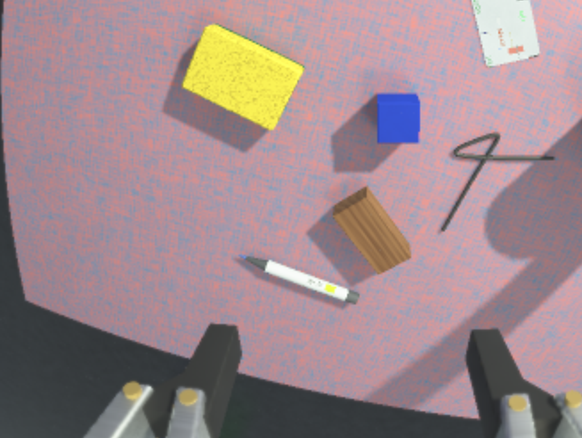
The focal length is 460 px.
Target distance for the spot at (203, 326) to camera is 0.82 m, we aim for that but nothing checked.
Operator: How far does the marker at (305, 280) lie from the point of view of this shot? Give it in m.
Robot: 0.51
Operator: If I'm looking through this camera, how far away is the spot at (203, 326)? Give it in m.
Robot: 0.591
